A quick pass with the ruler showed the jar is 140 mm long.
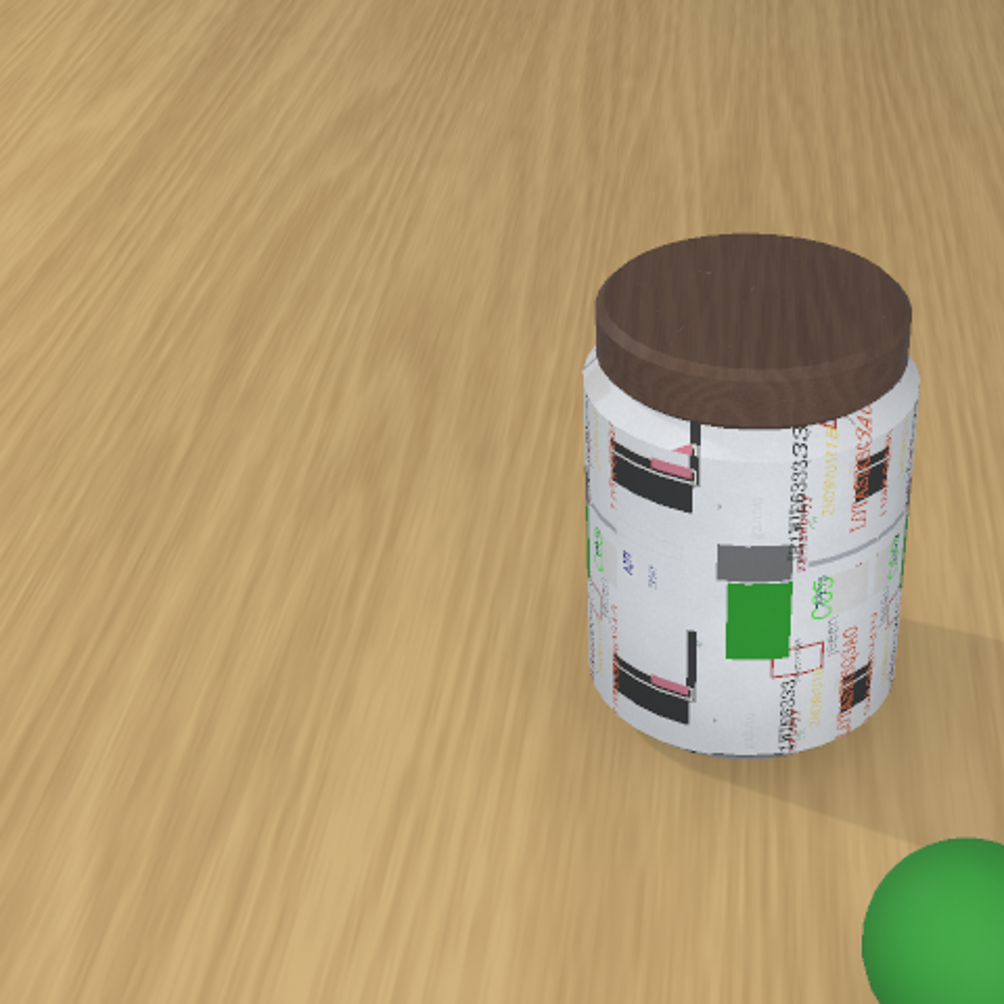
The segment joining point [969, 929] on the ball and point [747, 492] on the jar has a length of 118 mm.
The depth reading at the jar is 459 mm.
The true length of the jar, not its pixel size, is 140 mm.
